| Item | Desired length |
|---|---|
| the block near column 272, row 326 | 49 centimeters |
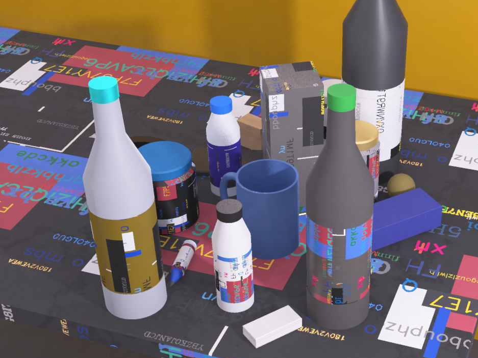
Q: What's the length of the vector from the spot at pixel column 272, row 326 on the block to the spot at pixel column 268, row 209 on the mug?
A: 15.9 centimeters
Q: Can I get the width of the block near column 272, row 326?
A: 3.2 centimeters
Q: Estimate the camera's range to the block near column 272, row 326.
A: 108.5 centimeters
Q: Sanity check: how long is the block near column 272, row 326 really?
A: 6.8 centimeters
